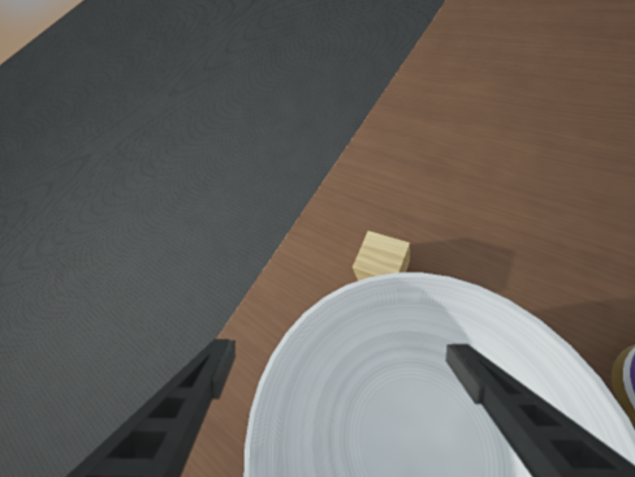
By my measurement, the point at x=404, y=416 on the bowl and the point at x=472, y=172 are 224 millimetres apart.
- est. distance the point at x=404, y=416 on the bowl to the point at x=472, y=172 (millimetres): 224
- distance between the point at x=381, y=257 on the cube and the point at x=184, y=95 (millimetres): 1934
